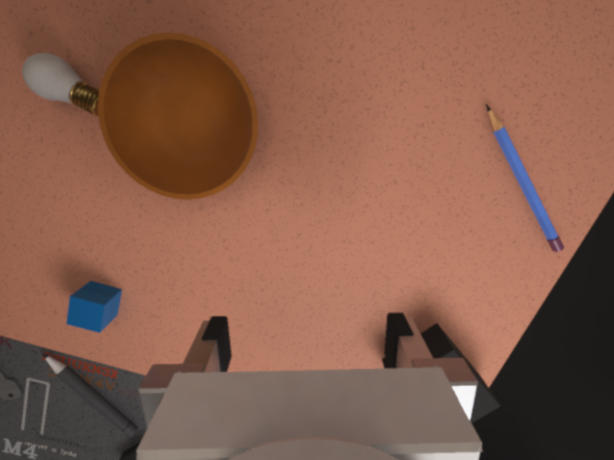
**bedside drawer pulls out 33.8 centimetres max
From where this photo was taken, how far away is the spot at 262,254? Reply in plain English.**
Approximately 23.2 centimetres.

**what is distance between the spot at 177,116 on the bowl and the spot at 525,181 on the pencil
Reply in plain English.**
They're about 21.7 centimetres apart.

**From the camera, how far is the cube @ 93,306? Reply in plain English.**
21.9 centimetres from the camera.

